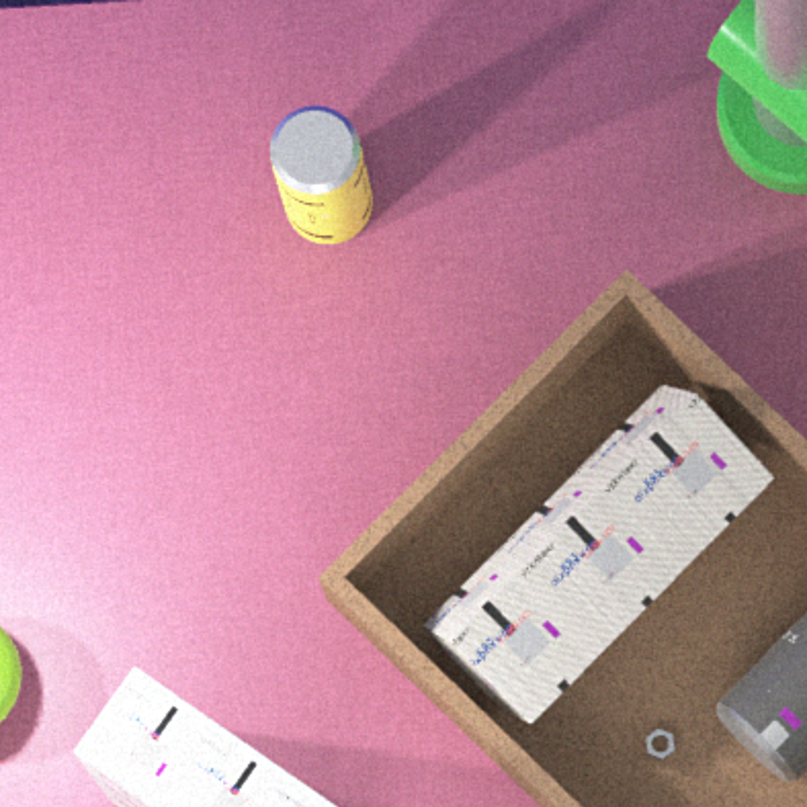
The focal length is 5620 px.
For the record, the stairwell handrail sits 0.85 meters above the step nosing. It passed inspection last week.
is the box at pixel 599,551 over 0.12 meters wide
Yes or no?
No
